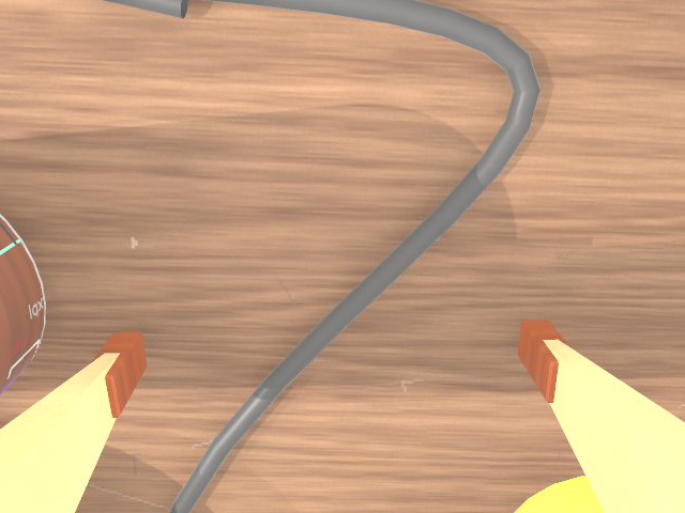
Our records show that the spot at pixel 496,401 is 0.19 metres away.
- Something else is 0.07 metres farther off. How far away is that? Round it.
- 0.26 metres.
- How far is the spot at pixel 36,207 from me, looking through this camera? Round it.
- 0.16 metres.
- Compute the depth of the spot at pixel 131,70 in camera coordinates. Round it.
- 0.15 metres.
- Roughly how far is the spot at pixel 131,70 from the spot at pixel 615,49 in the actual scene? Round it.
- 0.13 metres.
